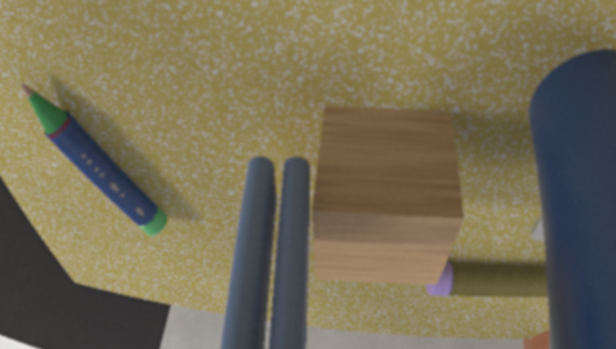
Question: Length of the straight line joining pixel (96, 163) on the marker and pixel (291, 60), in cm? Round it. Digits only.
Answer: 10

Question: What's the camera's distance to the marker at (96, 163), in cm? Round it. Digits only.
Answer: 19

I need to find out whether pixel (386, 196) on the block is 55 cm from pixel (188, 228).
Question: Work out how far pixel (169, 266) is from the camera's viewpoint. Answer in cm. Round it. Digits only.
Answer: 28

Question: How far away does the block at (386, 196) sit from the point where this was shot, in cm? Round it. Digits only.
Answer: 14

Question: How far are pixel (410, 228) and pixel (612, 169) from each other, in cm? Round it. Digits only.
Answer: 6

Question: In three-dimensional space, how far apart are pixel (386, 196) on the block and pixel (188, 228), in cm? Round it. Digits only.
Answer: 14

